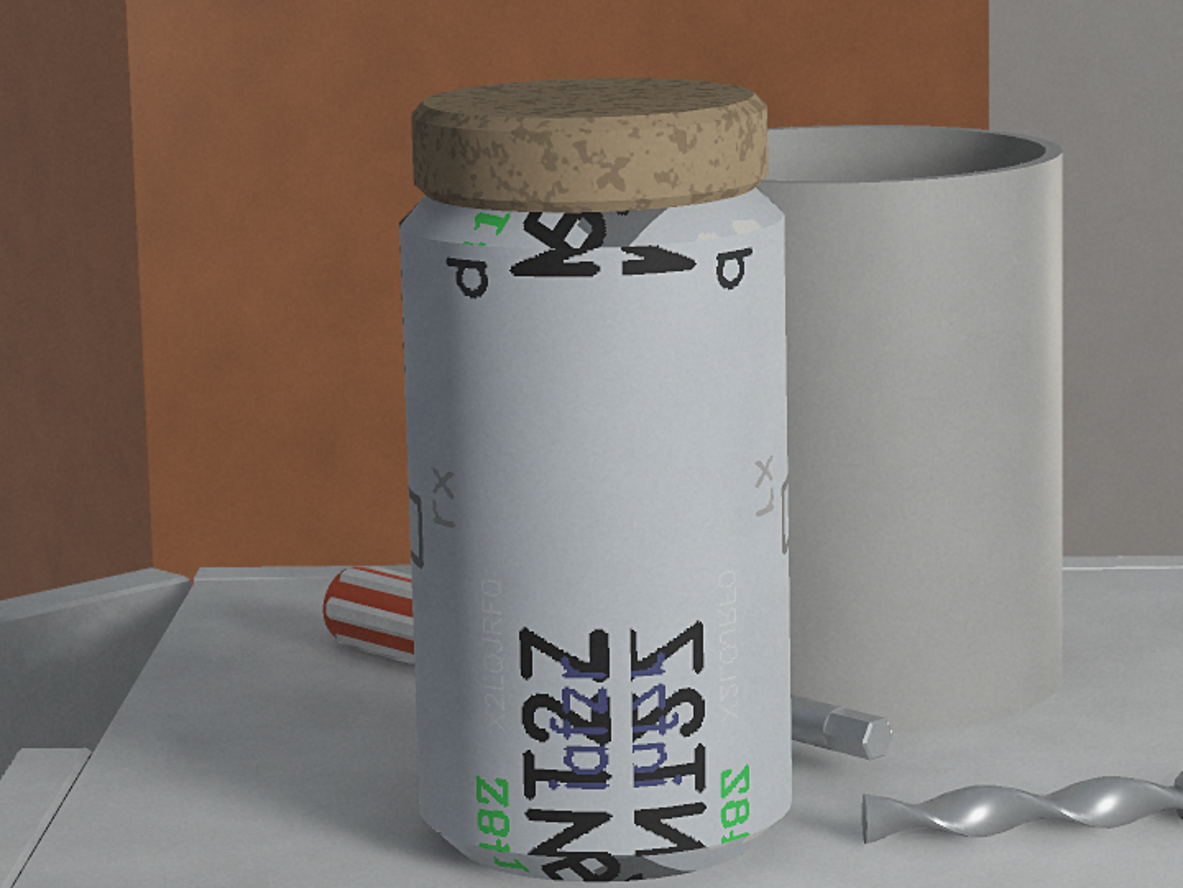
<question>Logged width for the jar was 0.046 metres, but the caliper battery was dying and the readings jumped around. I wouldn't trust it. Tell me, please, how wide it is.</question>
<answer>Roughly 0.062 metres.</answer>
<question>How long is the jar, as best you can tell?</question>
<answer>Roughly 0.133 metres.</answer>
